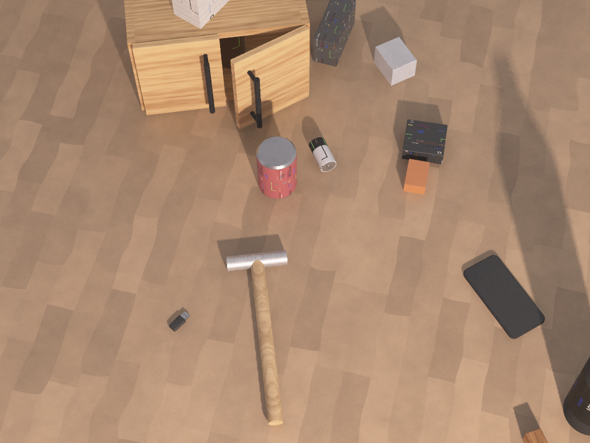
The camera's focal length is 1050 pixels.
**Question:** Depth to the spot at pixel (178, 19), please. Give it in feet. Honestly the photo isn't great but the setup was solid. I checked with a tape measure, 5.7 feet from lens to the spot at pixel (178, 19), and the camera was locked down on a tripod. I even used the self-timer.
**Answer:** 5.7 feet

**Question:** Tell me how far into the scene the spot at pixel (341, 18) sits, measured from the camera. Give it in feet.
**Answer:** 6.2 feet

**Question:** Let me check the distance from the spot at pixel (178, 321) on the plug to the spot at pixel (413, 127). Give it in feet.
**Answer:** 1.7 feet

